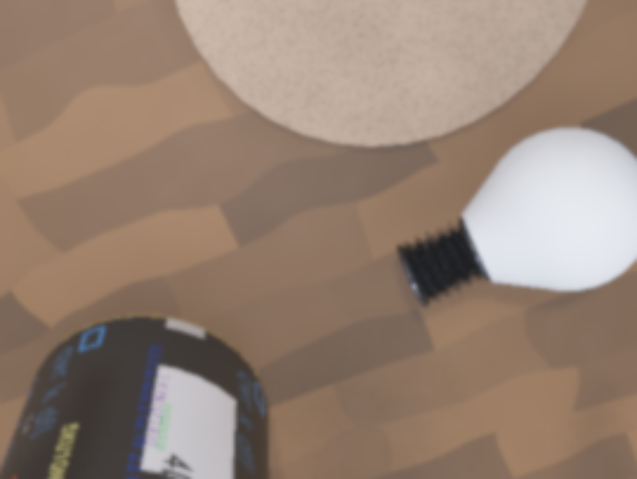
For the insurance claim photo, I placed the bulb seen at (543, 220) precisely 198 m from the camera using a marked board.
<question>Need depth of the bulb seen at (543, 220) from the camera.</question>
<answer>About 198 mm, going by the photo. Is 198 m a typo?</answer>
